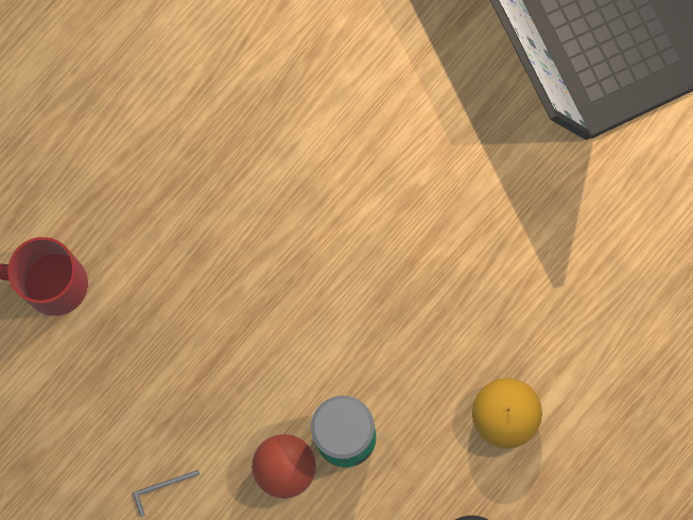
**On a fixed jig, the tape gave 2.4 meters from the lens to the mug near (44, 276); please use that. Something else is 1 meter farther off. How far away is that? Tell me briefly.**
It works out to 3.4 meters.

